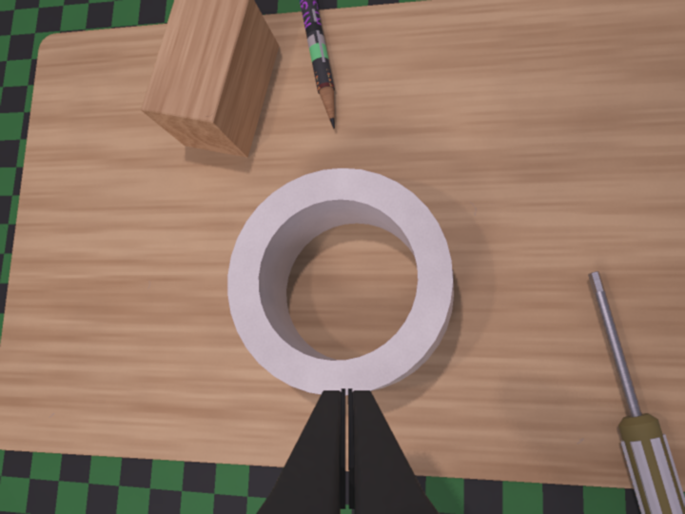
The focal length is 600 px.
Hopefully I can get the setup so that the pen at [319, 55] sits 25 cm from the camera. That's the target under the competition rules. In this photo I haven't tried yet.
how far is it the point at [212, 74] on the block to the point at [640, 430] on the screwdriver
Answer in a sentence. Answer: A string stretched from the point at [212, 74] on the block to the point at [640, 430] on the screwdriver would measure 26.7 cm.
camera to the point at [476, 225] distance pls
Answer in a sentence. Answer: The depth of the point at [476, 225] is 32 cm.
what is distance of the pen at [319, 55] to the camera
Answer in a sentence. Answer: The distance from the camera to the pen at [319, 55] is 34.5 cm.
